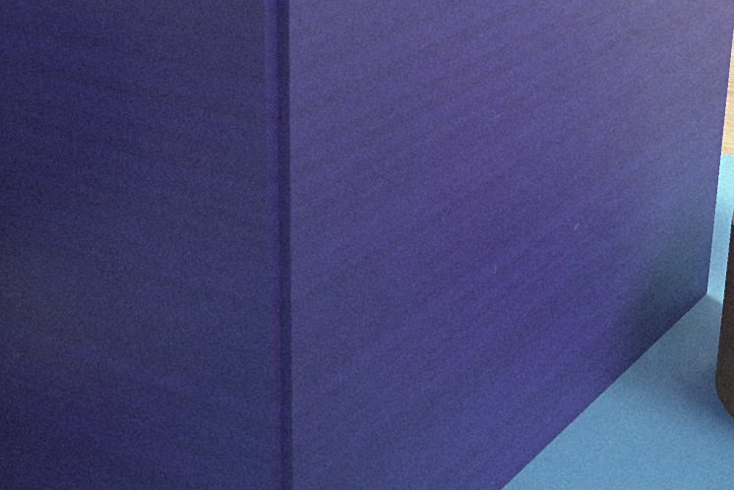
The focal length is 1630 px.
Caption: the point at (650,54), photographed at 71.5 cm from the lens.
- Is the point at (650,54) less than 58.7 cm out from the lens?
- no
